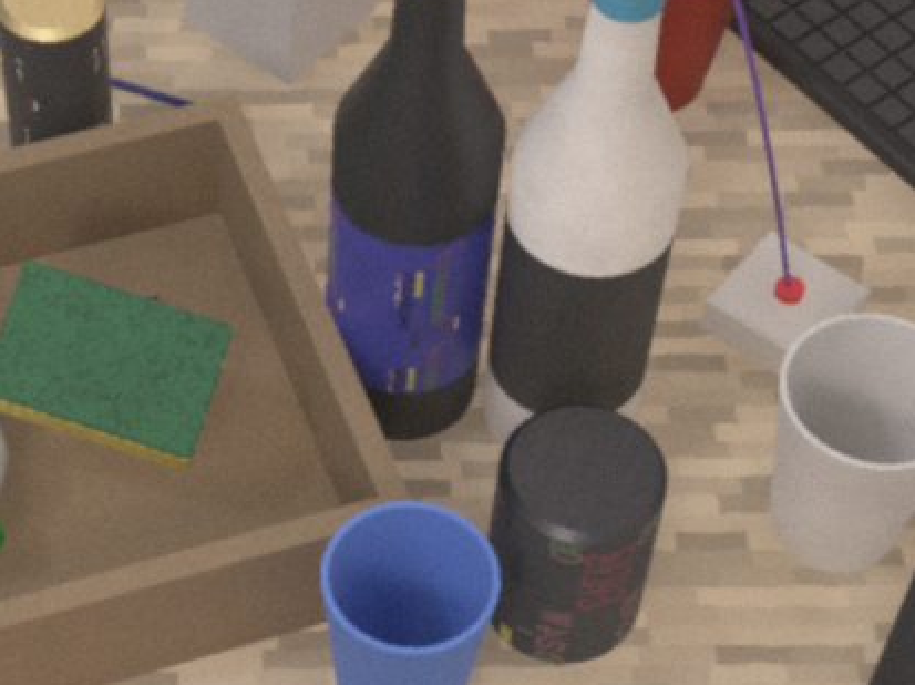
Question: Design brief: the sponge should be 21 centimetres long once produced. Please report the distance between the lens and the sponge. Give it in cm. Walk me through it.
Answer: Physical size ≈ 10.0 cm
Edge pixels: (1, 331), (210, 398)
Apparent size = √((210 - 1)² + (398 - 331)²) = 219 px
Focal length ≈ 2670 px
Depth = focal length · physical size / apparent size = 2670 · 10.0 / 219 = 121.9 cm
